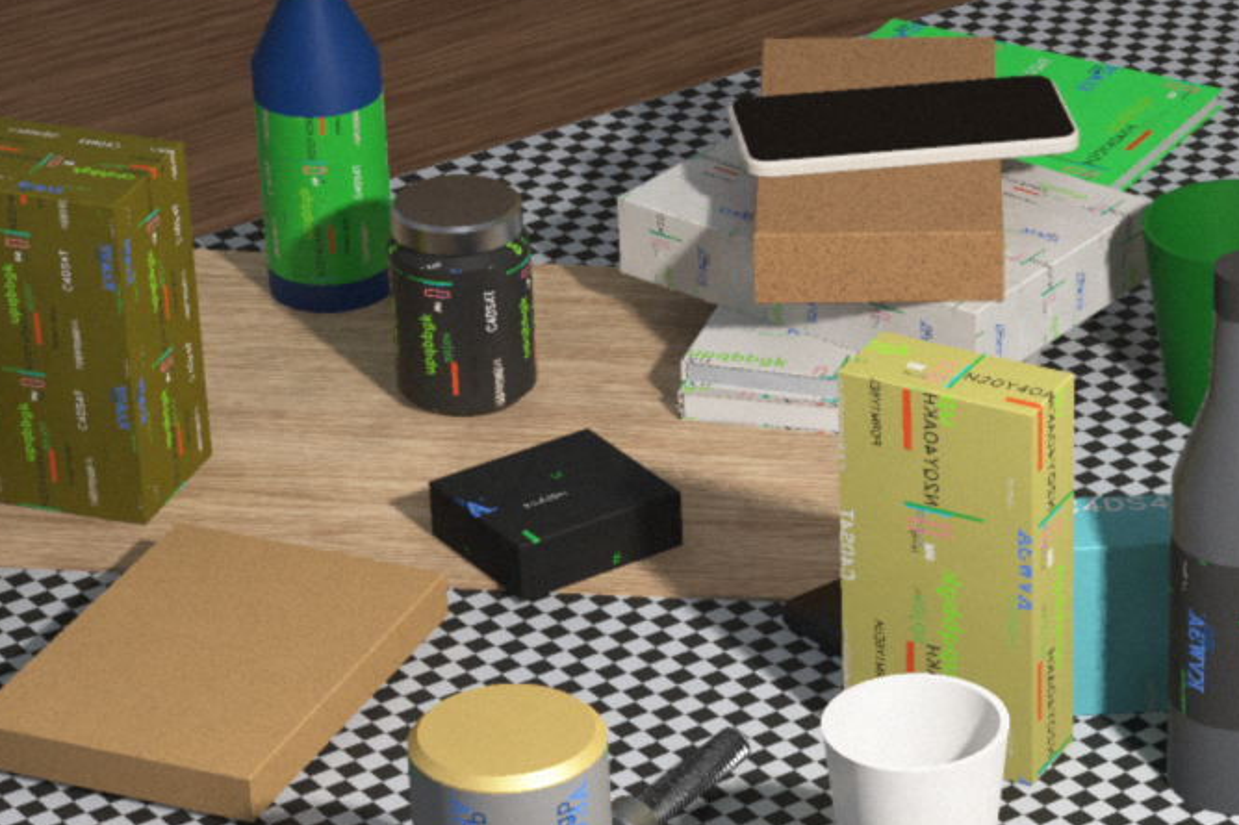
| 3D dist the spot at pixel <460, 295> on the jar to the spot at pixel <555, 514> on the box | 0.15 metres |
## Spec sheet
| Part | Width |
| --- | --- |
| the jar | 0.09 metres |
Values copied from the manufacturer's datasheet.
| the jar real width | 0.09 metres |
